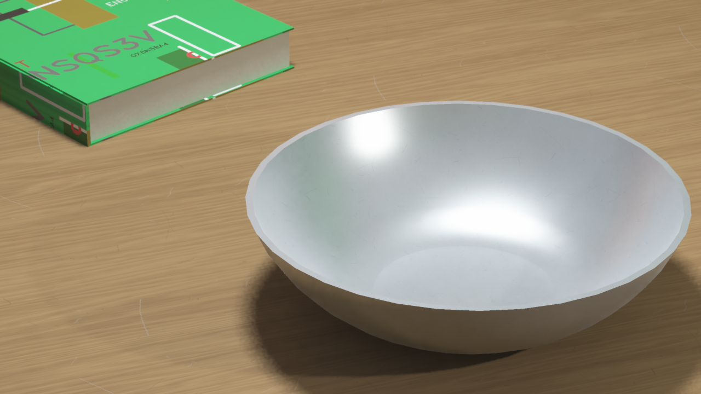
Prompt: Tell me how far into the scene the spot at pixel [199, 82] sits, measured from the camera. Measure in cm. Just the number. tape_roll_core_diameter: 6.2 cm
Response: 115.6

